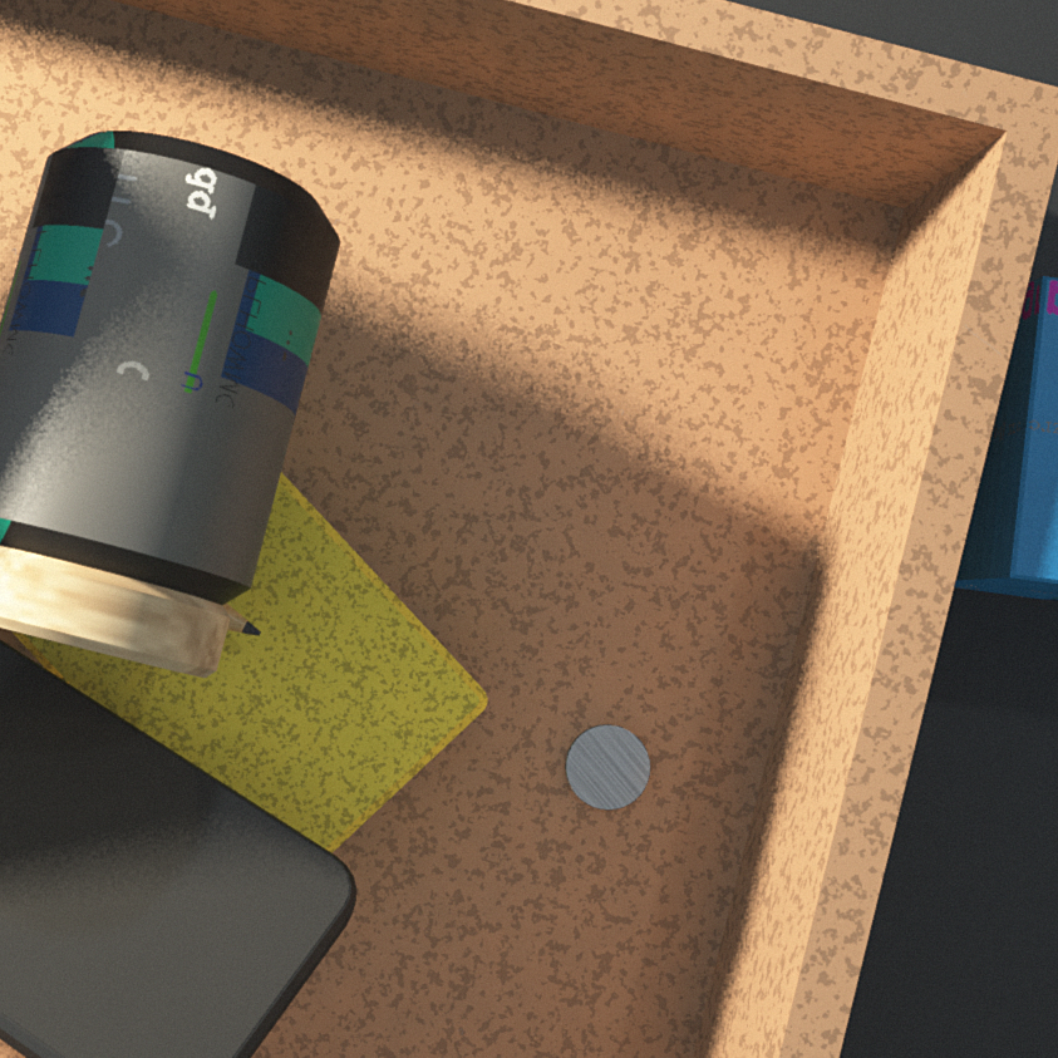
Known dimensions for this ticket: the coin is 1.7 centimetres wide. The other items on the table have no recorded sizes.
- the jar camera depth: 27.9 centimetres
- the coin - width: 1.7 centimetres
